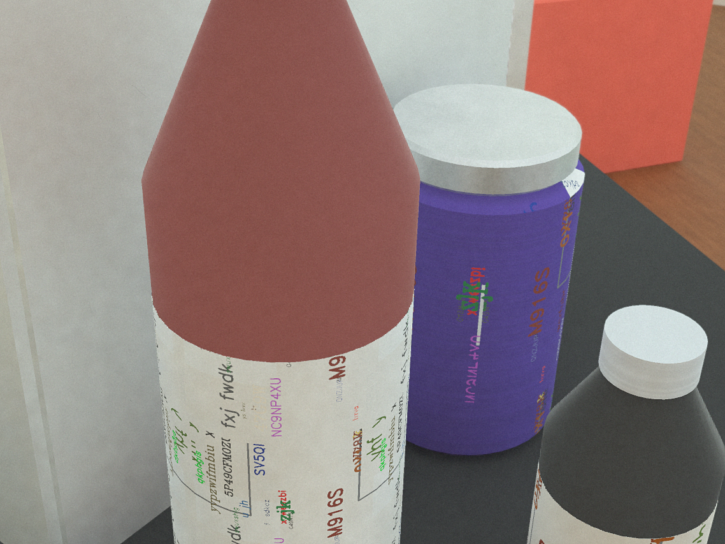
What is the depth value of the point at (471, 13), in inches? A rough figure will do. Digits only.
20
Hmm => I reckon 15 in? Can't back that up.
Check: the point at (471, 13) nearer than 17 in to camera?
no
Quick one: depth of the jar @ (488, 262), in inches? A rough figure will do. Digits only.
17
